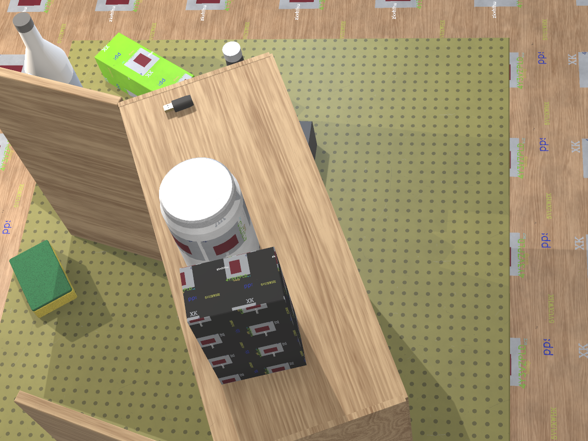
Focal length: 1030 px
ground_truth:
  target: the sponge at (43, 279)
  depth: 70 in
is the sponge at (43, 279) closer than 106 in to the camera Yes
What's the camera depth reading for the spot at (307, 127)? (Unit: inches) 71.2 in
